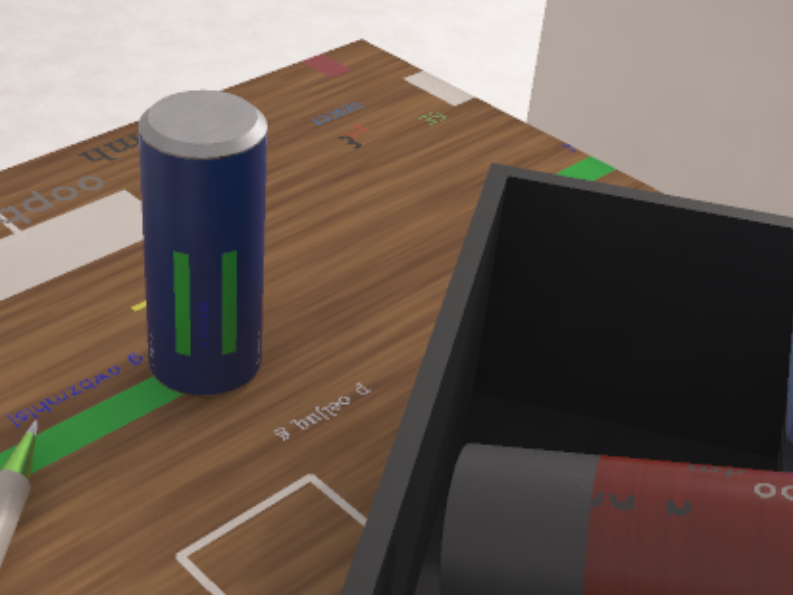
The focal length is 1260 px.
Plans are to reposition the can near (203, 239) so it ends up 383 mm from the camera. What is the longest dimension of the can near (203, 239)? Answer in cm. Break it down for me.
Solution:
Depth ≈ 55.0 cm
Opposite edges: (203, 91), (203, 395)
Size in pixels = 395 − 91 = 304 px
True size = depth × size in pixels / focal length = 55.0 × 304 / 1260 = 13.3 cm
